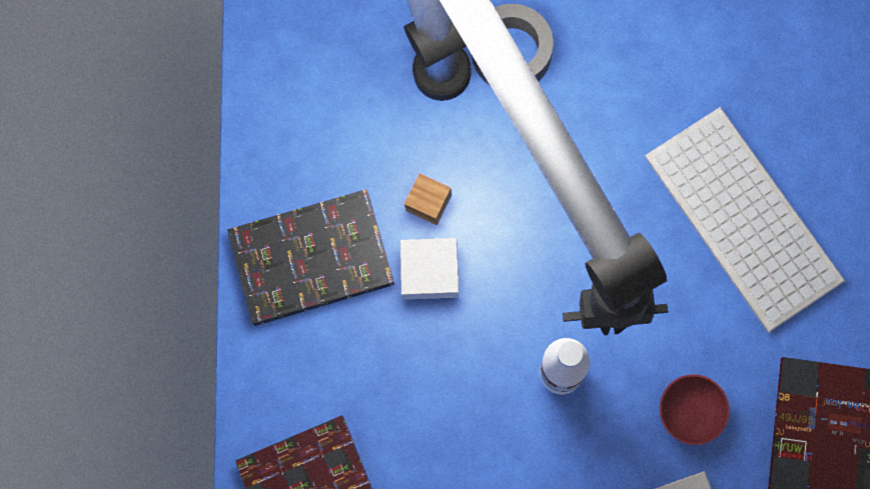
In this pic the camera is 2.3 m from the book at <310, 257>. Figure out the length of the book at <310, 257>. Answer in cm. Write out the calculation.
Distance = 230.0 cm (given)
Opposite edges: (241, 277), (381, 236)
Apparent size = sqrt((381 - 241)^2 + (277 - 236)^2) = 146 px
Focal length: about 1410 px
Physical size = distance * apparent size / focal length = 230.0 * 146 / 1410 = 23.8 cm
